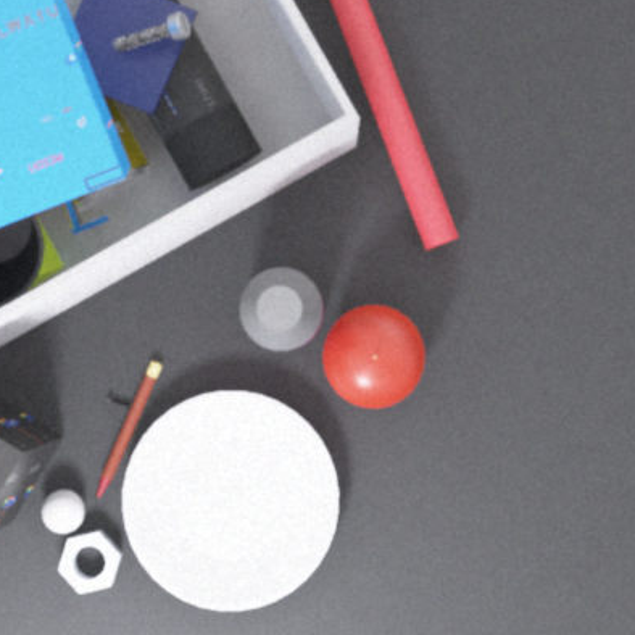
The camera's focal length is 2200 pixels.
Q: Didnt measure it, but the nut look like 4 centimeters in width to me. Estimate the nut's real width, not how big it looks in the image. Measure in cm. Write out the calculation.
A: Depth: about 156.7 cm
Edge pixels: (59, 569), (120, 554)
Apparent size = sqrt((120 - 59)^2 + (569 - 554)^2) = 63 px
Real size = depth * apparent size / focal length = 156.7 * 63 / 2200 = 4.5 cm
